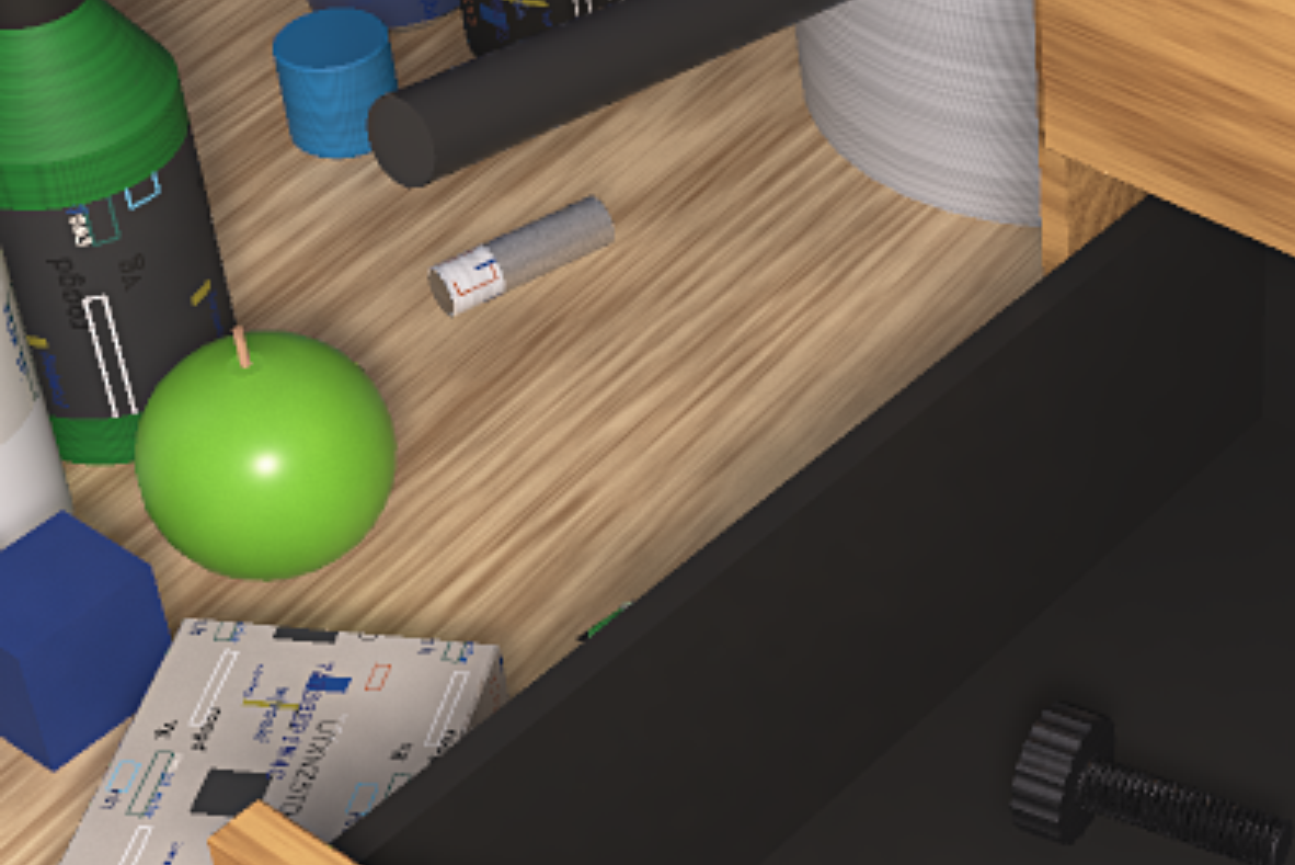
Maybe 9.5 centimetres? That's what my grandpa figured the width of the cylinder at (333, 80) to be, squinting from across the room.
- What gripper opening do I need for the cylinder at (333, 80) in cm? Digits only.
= 3.1
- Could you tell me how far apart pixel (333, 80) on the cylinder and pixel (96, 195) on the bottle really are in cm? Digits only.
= 14
